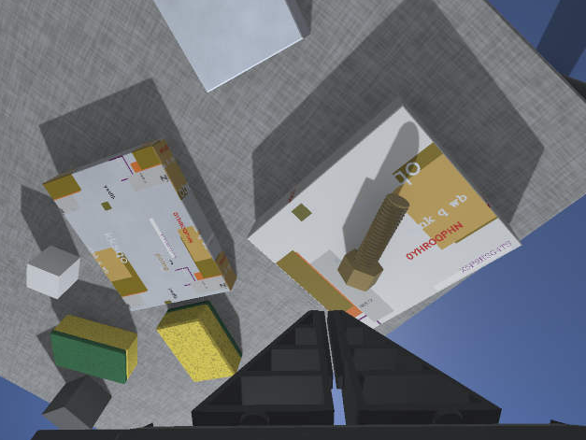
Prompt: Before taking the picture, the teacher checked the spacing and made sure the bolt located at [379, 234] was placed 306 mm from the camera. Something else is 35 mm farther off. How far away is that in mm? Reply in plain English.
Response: Going by the figure you gave, it's 341 mm.

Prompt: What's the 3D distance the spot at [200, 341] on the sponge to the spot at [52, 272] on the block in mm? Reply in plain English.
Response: 176 mm

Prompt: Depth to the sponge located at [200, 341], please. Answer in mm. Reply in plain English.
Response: Depth: 438 mm.

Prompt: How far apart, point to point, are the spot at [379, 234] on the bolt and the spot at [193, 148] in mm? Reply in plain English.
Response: I get 186 mm.

